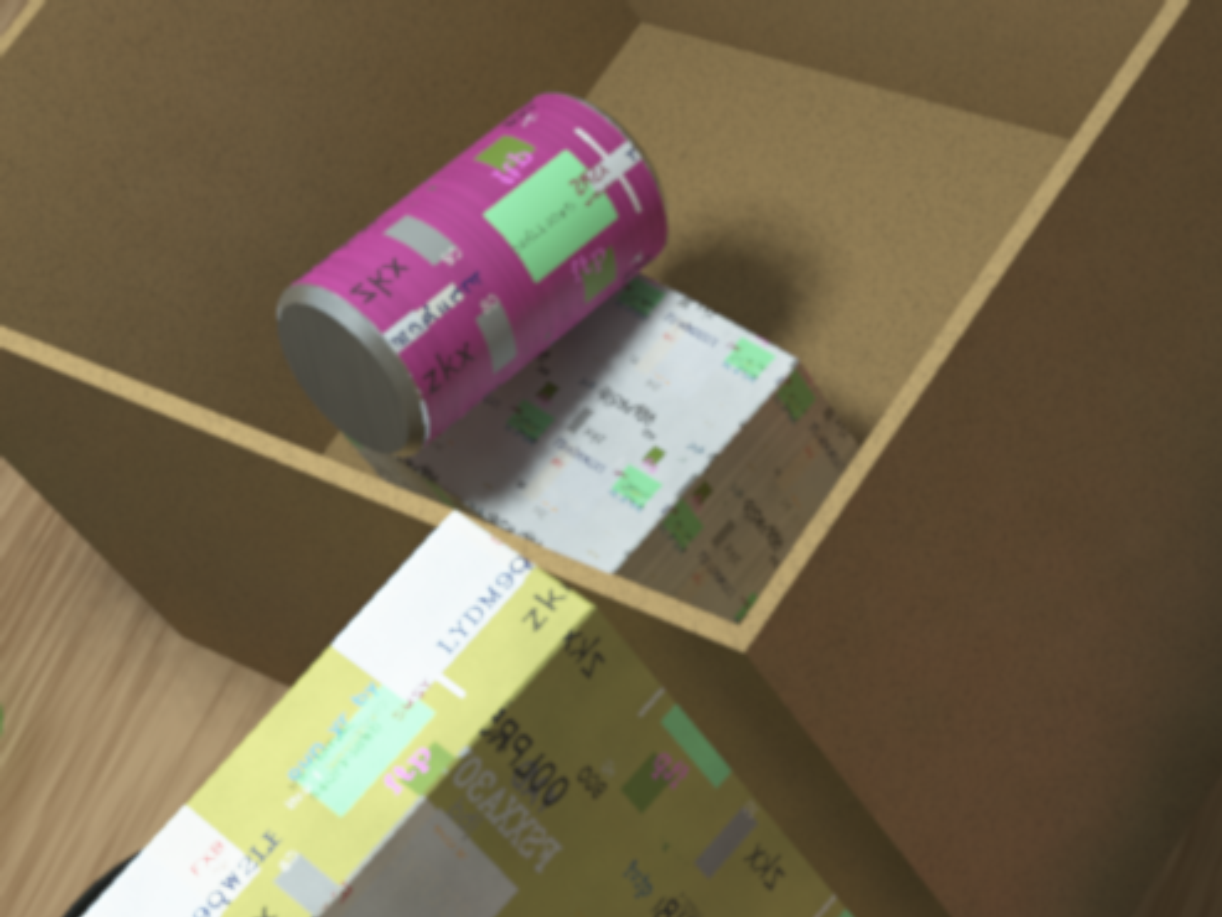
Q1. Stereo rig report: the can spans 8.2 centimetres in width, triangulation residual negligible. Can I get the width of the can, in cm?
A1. 8.2 centimetres

